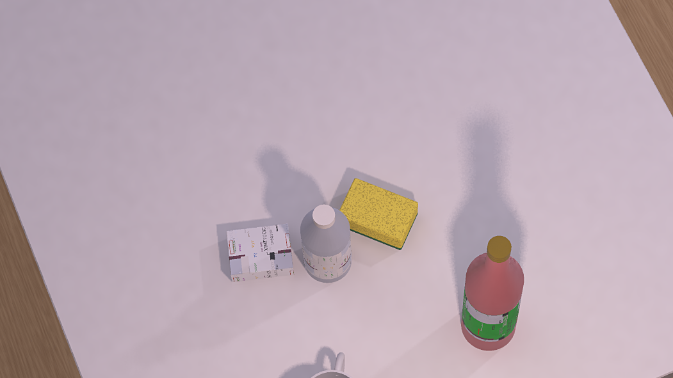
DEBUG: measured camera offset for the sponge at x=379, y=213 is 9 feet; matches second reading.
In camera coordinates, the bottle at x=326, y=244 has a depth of 8.6 feet.
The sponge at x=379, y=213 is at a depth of 9 feet.
